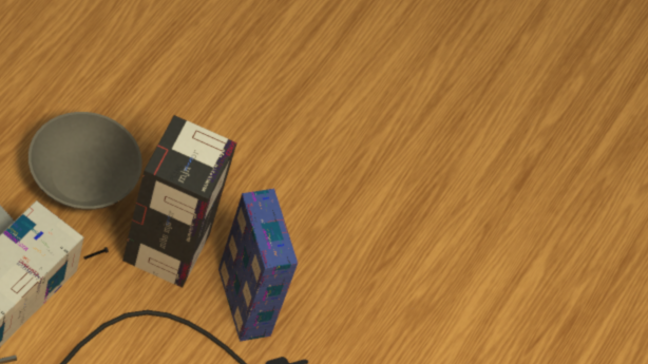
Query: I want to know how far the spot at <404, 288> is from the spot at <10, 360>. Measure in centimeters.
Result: 45 cm
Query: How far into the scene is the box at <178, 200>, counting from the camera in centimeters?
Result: 231 cm
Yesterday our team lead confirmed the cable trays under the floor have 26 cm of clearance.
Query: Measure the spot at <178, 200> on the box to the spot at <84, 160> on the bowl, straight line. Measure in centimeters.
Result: 23 cm
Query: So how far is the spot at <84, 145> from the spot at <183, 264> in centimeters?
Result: 20 cm
